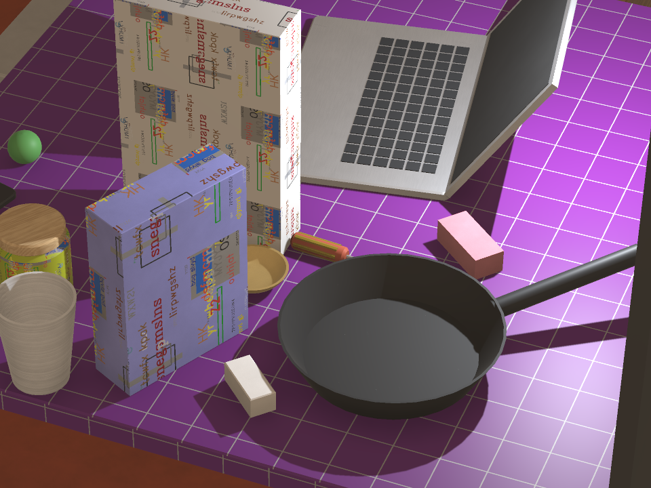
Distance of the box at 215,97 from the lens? approximately 2.55 metres
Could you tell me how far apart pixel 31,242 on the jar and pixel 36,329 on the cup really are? approximately 0.15 metres
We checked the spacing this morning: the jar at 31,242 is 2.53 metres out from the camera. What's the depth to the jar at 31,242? 2.53 metres
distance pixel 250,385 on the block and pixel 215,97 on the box approximately 0.32 metres
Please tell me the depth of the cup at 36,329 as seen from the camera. approximately 2.41 metres
